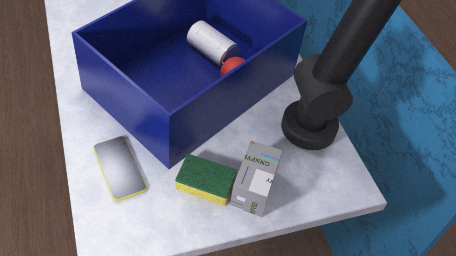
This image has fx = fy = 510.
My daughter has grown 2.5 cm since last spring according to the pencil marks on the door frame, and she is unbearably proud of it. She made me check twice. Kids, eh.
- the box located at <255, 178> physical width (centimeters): 6.5
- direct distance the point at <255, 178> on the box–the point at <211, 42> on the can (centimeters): 38.6
